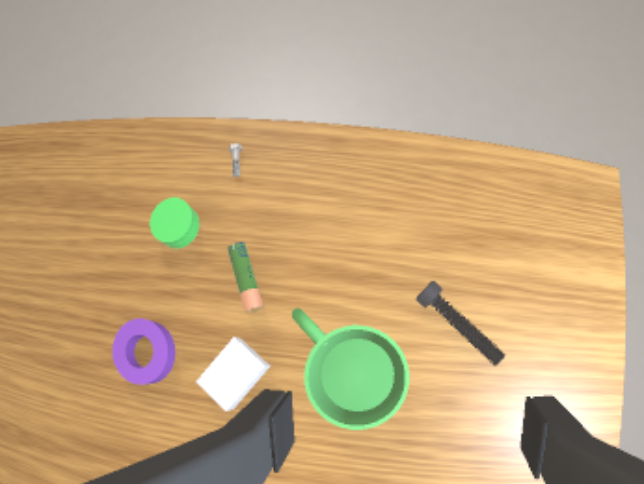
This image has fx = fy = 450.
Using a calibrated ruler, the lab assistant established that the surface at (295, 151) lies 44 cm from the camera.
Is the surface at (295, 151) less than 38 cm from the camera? no
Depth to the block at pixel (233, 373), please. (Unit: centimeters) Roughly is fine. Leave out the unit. 36
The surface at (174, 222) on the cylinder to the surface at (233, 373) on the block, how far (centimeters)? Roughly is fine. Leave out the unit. 15
